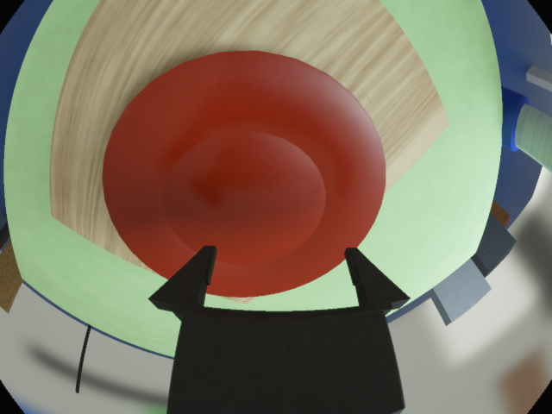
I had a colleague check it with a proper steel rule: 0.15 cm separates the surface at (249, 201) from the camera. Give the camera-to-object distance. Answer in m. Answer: Roughly 0.15 meters. The 0.15 cm figure must have the wrong number or unit.
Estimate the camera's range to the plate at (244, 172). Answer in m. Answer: 0.135 meters
